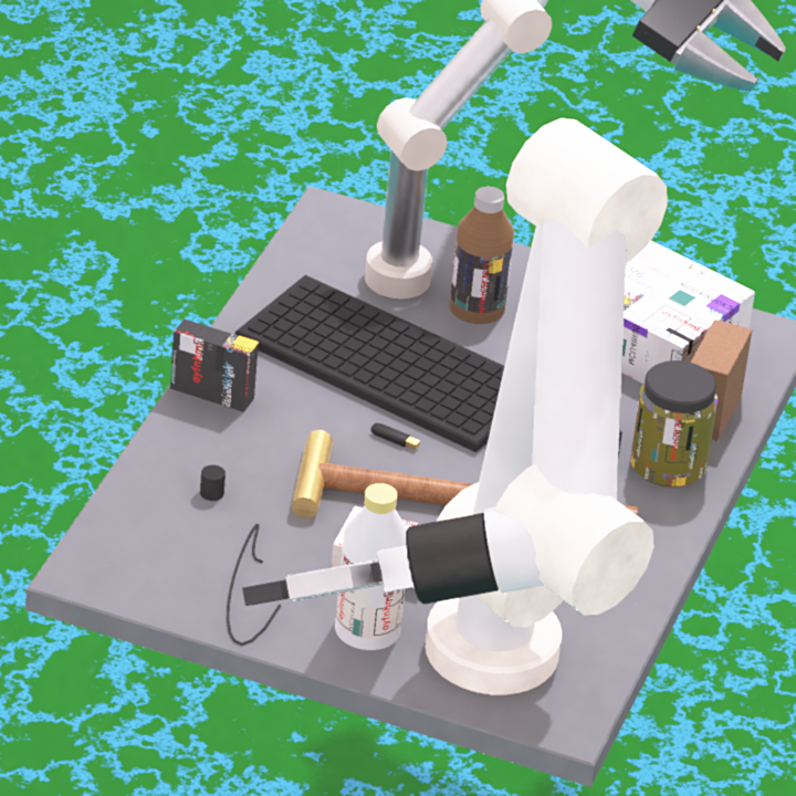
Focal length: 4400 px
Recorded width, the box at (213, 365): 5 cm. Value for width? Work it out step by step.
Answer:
Actual size ~ 5.0 cm (as stated)
So the width is 5.0 cm.
